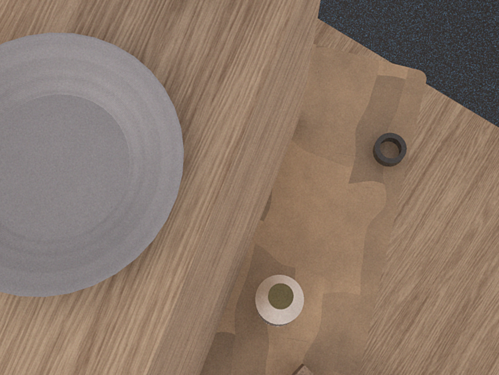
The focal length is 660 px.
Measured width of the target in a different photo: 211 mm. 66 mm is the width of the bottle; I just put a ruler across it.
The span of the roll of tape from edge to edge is 58 mm.
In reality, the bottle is 66 mm wide.
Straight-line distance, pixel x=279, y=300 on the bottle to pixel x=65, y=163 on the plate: 405 mm.
